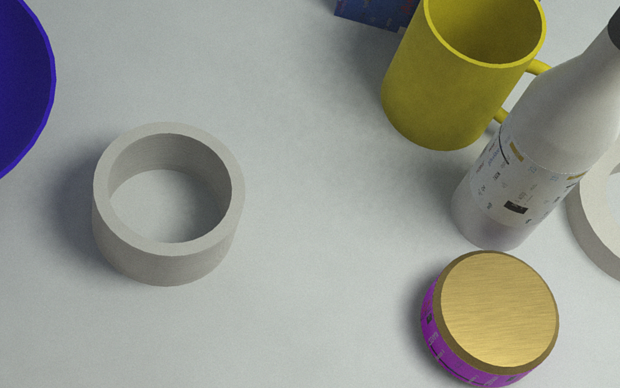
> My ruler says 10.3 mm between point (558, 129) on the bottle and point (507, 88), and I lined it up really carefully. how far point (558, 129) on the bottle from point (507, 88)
Roughly 10.3 centimetres. The 10.3 mm figure must have the wrong number or unit.
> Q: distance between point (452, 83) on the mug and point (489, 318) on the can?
About 15.4 centimetres
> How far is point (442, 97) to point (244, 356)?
About 21.5 centimetres
